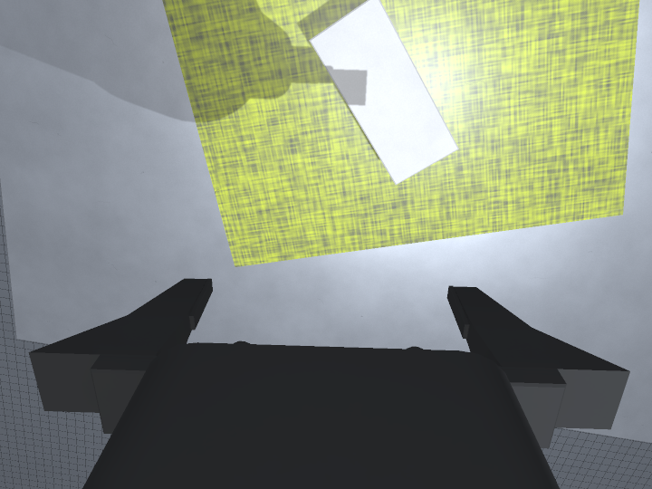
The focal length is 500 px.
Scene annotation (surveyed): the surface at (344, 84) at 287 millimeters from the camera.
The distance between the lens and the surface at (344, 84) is 287 millimeters.
